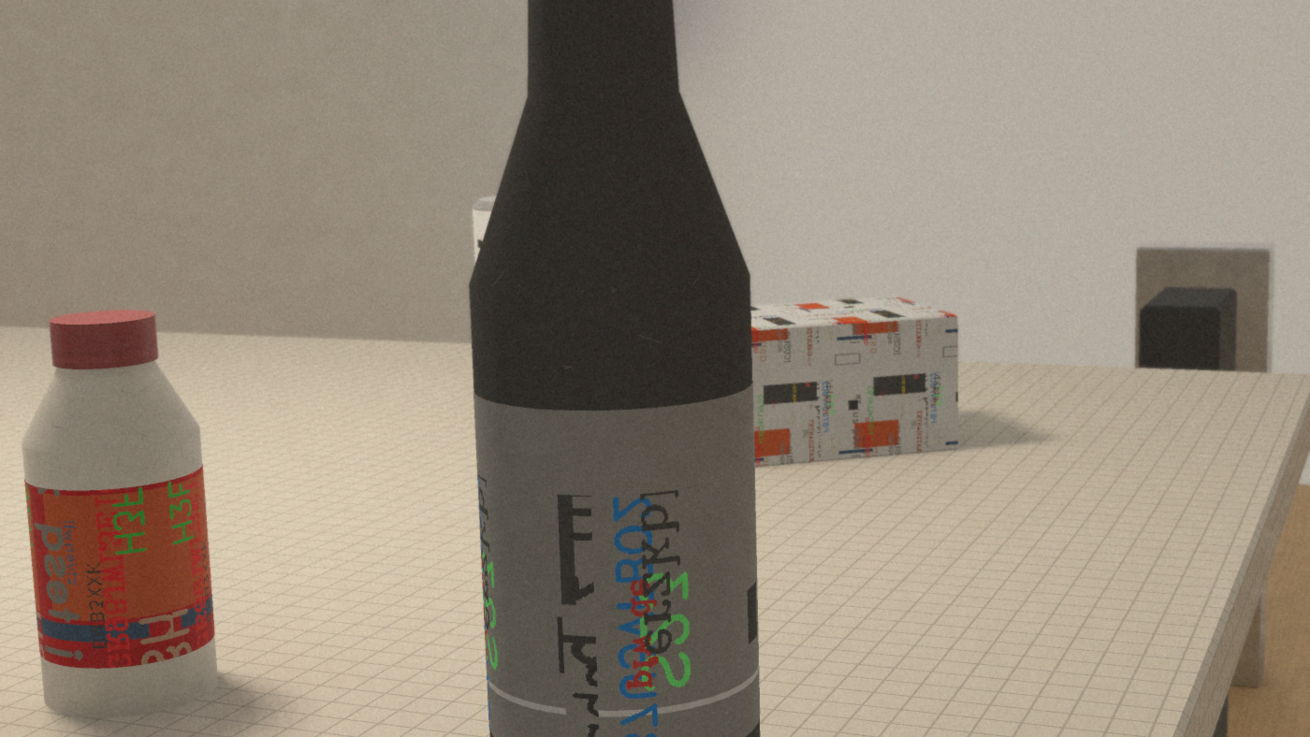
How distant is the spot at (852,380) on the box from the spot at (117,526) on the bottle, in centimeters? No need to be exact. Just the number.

40

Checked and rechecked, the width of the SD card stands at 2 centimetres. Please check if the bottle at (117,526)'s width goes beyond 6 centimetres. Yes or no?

No

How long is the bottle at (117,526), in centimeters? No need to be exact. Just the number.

12

